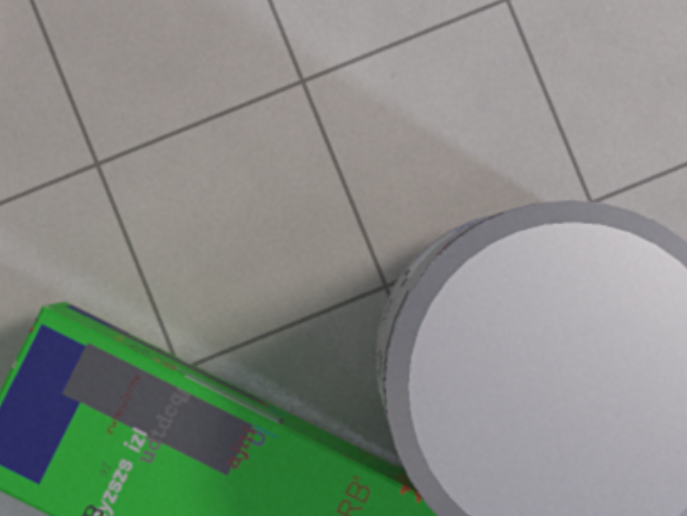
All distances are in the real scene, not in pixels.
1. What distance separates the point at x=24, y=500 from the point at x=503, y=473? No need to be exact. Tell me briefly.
12 cm or so.
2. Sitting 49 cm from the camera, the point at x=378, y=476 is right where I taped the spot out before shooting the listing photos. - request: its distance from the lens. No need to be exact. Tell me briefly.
It's 49 cm, as stated.
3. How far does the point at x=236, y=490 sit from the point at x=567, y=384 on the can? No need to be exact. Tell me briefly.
Straight line: 10 cm.
